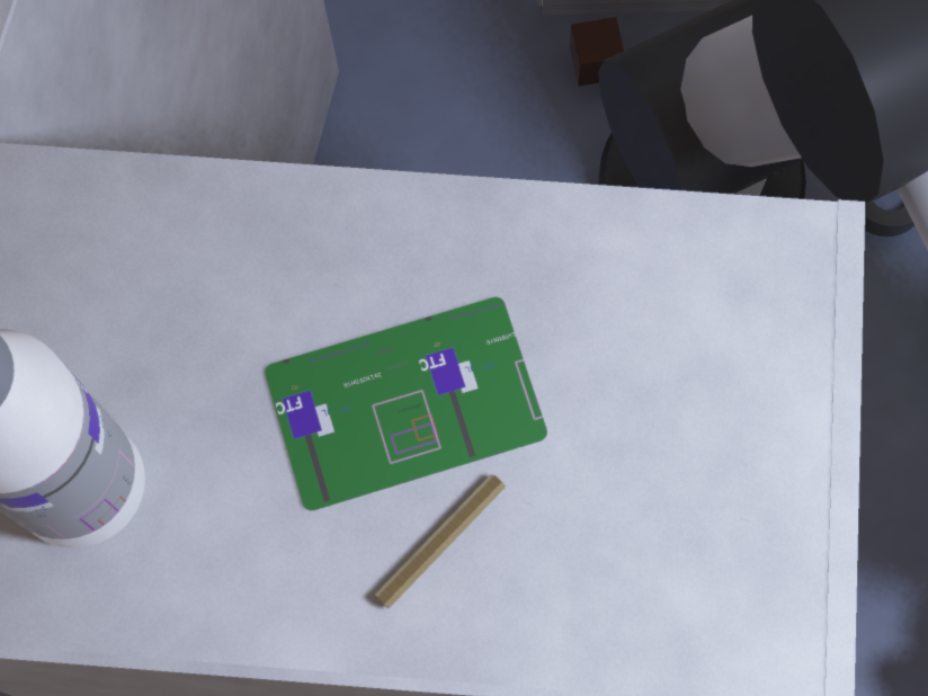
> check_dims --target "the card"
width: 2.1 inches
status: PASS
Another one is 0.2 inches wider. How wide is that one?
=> That comes to 2.3 inches.
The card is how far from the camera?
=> Depth: 21.5 inches.
